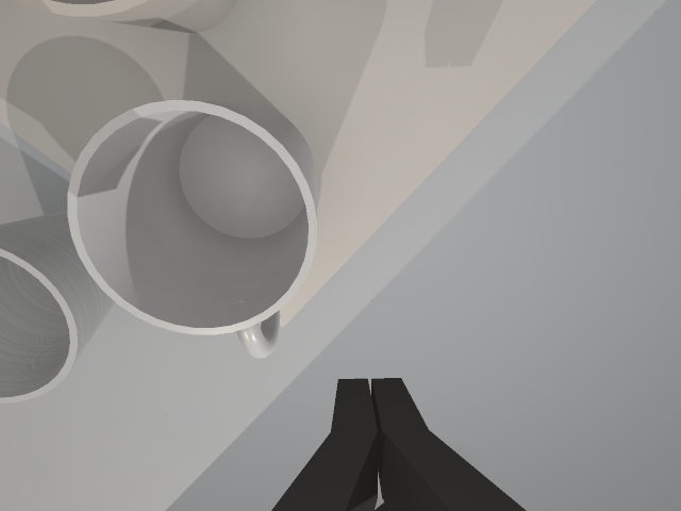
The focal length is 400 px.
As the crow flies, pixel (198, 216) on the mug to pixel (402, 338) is 113.8 centimetres.
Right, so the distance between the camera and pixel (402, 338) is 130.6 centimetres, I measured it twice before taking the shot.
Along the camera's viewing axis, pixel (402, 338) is 130.6 centimetres out.
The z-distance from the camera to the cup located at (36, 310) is 21.8 centimetres.
